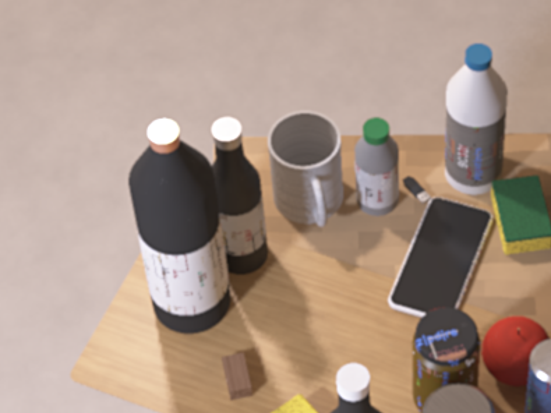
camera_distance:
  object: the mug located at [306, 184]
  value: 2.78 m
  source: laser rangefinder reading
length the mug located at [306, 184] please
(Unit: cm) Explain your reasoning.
Distance ≈ 278.0 cm (given)
Opposite edges: (303, 111), (308, 222)
Span in pixels = sqrt((308 - 303)^2 + (222 - 111)^2) = 111 px
Focal length ≈ 1960 px
True span = distance * span in pixels / focal length = 278.0 * 111 / 1960 = 15.7 cm
